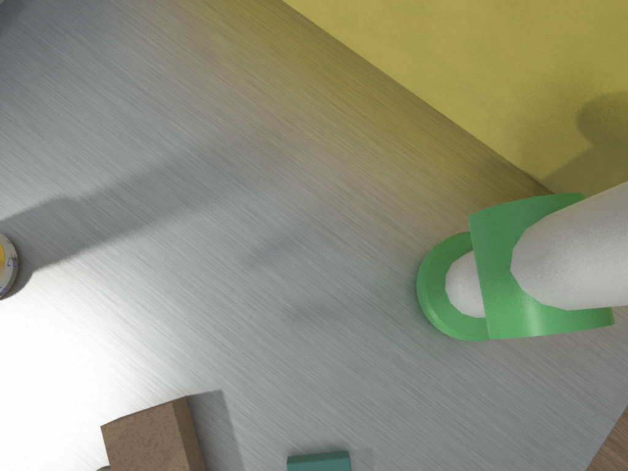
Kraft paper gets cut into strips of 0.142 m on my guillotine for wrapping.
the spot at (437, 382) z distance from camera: 0.595 m
